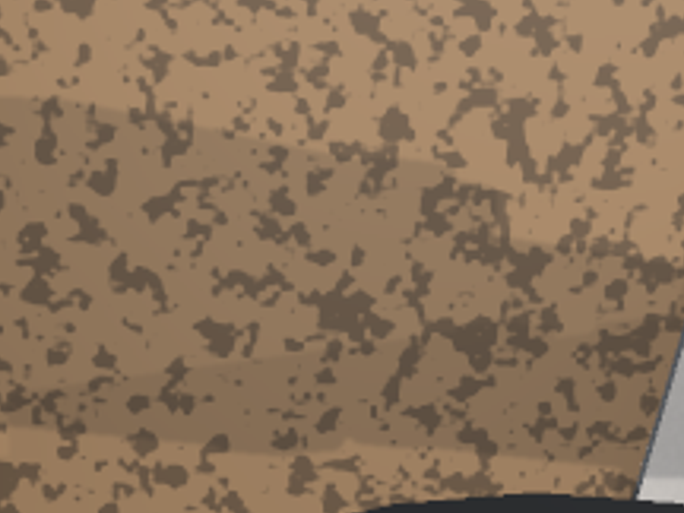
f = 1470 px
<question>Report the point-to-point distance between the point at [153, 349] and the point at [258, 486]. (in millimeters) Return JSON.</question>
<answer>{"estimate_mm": 19}</answer>
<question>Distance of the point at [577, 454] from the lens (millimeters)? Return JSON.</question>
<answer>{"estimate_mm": 158}</answer>
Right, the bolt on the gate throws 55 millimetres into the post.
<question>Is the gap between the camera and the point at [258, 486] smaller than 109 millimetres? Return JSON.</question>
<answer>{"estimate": false}</answer>
